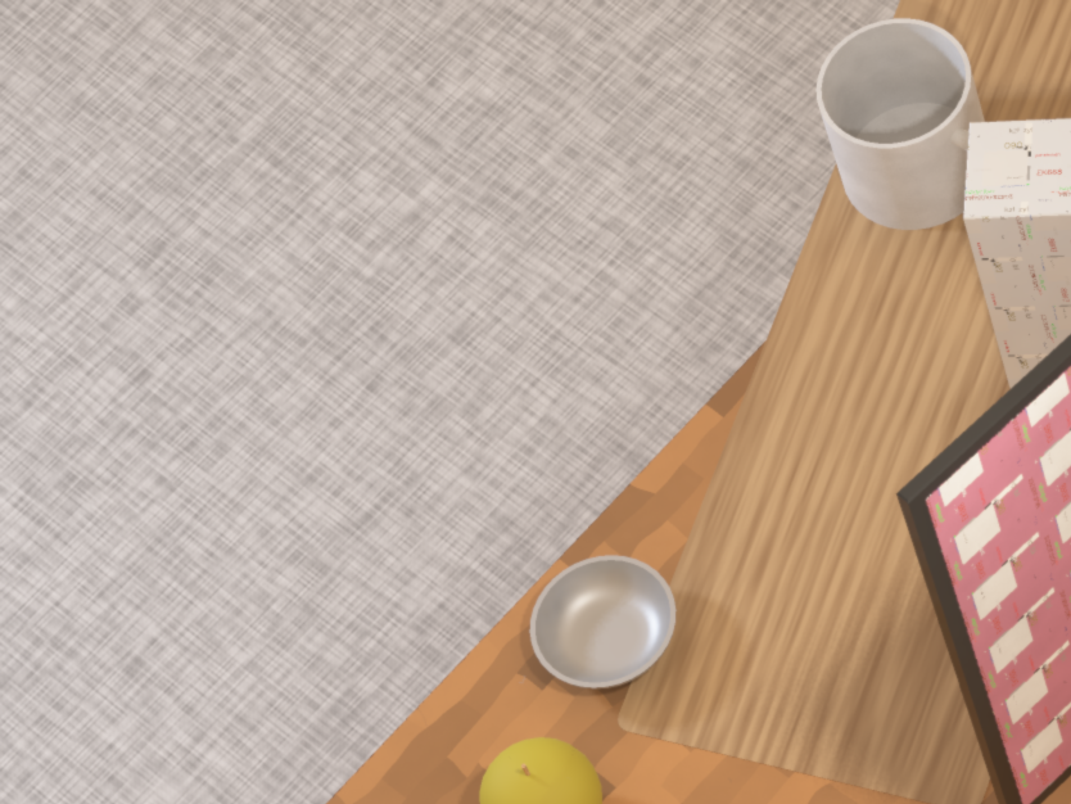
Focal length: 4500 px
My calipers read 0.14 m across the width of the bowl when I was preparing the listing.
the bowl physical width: 0.14 m
